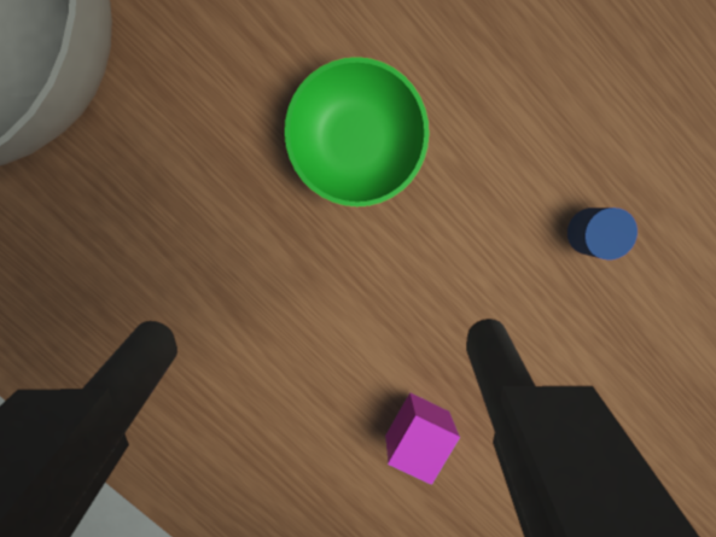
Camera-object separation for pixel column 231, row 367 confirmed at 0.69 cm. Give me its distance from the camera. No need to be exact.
That 0.69 cm doesn't fit this picture. I'd estimate 30 cm.

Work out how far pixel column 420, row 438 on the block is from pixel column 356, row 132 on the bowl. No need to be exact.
About 21 cm

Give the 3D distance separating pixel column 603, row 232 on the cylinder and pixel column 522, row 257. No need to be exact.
About 5 cm

